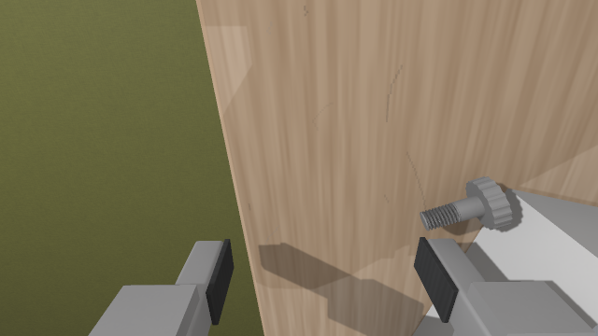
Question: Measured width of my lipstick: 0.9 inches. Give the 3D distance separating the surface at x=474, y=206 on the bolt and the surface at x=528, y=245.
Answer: ~0.9 inches

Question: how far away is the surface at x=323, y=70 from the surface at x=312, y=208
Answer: ~2.2 inches

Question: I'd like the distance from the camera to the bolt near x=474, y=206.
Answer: ~4 inches

